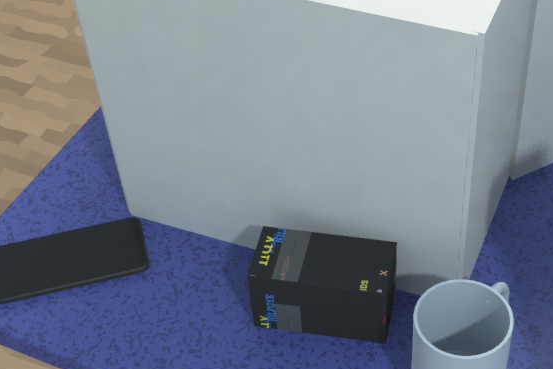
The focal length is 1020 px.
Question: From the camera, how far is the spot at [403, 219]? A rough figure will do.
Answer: 95 centimetres

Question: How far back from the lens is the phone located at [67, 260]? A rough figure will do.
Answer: 108 centimetres

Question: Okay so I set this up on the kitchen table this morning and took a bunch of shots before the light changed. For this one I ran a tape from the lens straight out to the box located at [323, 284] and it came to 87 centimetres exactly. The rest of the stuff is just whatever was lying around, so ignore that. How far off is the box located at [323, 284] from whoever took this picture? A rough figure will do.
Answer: 87 centimetres

